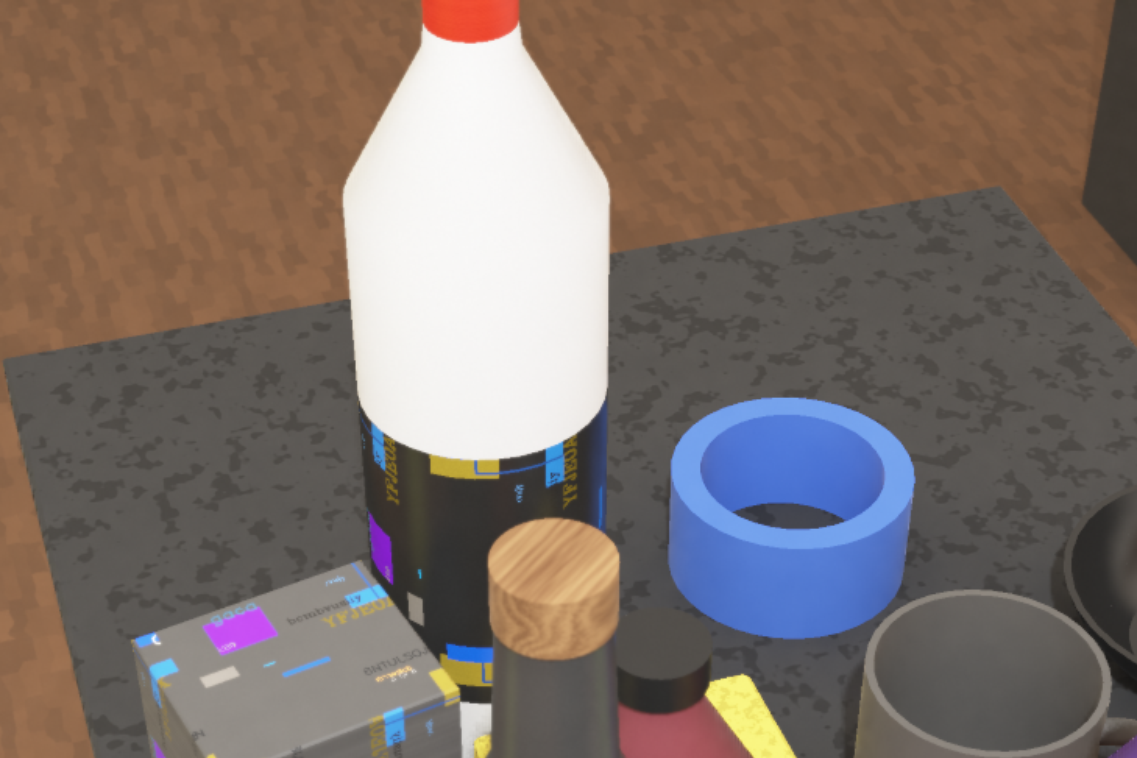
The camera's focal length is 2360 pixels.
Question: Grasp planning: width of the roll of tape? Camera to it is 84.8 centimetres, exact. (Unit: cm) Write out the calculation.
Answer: Distance ≈ 84.8 cm (given)
Edge pixels: (670, 510), (908, 525)
Span in the image = √((908 − 670)² + (525 − 510)²) = 238 px
Real span = distance × span in the image / focal length = 84.8 × 238 / 2360 = 8.6 cm
